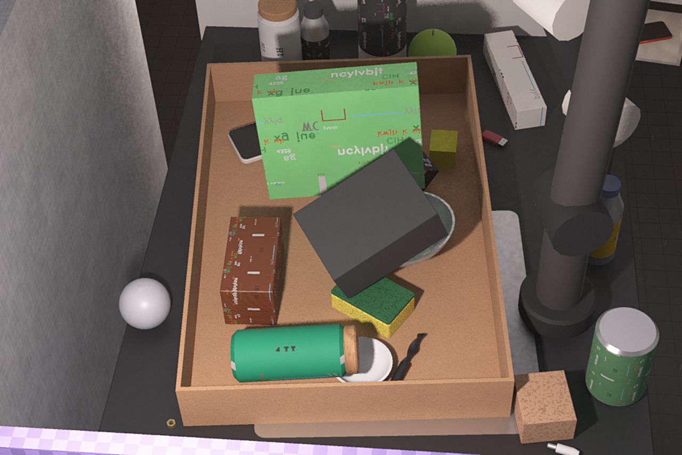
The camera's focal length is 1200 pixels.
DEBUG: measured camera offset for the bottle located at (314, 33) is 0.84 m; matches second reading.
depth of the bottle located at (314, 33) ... 0.84 m
